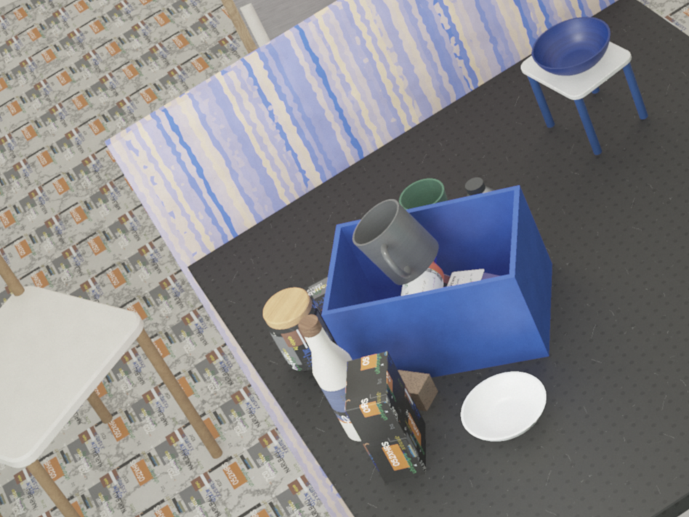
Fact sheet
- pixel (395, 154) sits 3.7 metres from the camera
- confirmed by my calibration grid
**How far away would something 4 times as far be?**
14.8 metres

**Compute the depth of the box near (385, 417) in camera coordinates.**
2.92 metres

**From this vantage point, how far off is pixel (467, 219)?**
3.21 metres

